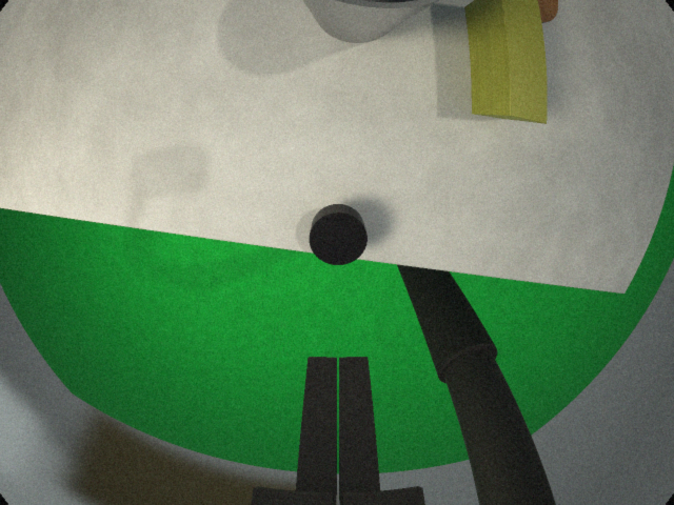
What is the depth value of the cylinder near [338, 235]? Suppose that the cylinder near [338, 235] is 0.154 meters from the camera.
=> 0.154 meters
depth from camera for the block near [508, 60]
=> 0.081 meters
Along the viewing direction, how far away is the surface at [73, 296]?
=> 0.978 meters
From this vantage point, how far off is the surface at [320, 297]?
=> 0.945 meters
